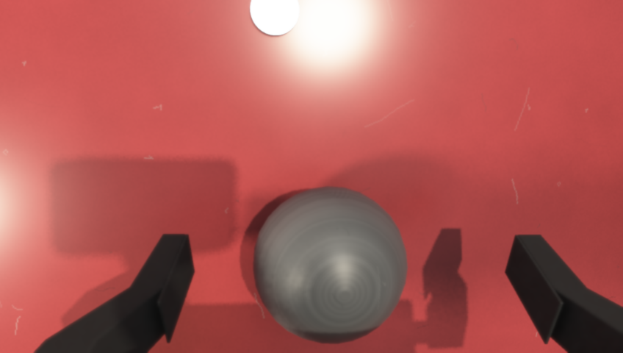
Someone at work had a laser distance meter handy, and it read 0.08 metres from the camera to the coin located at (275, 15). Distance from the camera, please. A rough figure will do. 0.08 metres
